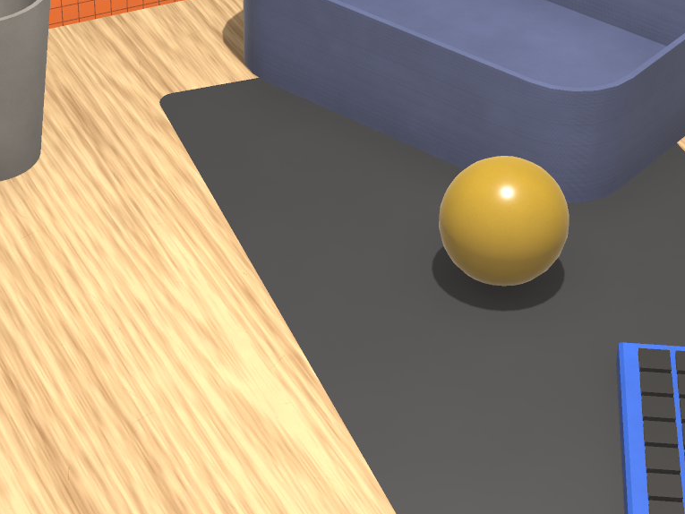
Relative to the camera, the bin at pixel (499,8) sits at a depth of 1317 mm.
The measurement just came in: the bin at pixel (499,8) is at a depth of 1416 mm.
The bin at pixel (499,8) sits 1416 mm from the camera.
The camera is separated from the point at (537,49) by 1369 mm.
